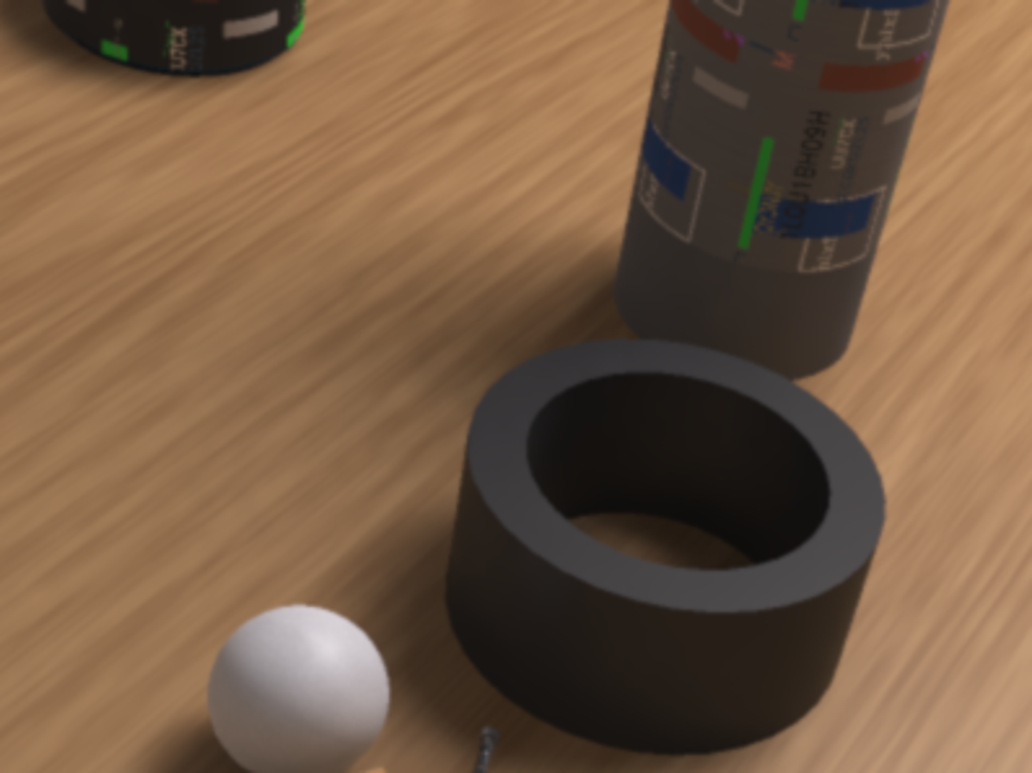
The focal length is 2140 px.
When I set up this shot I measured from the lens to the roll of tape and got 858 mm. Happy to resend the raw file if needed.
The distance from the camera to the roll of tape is 858 mm.
